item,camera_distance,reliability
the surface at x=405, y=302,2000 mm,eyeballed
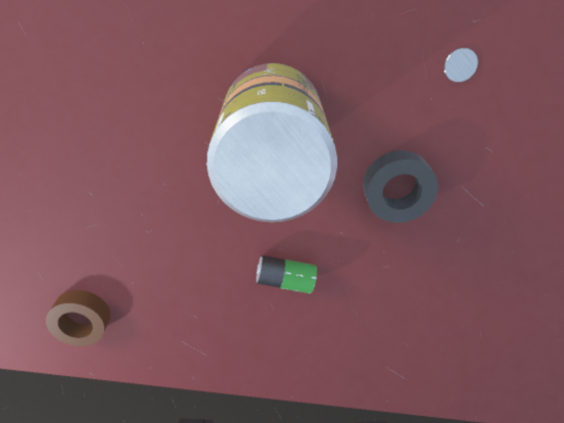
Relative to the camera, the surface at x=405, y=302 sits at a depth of 449 mm.
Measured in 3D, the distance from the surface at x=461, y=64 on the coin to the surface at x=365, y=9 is 83 mm.
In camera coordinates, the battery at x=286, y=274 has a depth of 400 mm.
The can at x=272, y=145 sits 251 mm from the camera.
